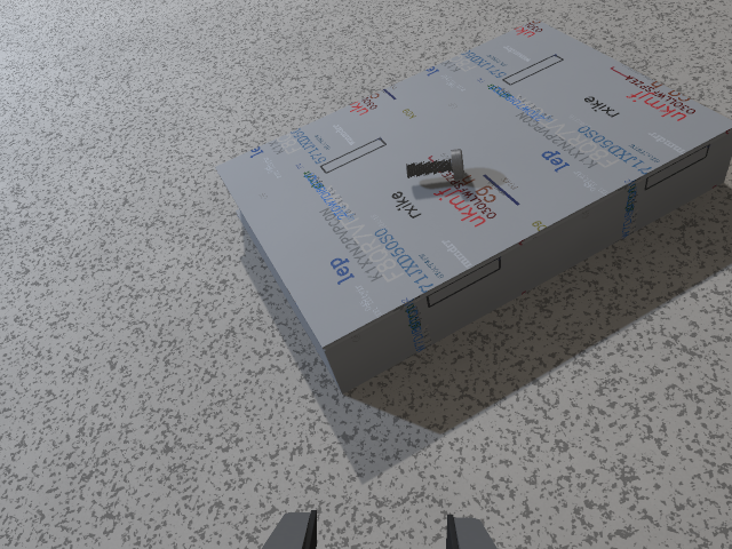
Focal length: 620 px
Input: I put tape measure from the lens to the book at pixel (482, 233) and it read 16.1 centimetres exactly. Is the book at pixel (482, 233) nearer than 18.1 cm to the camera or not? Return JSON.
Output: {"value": true}
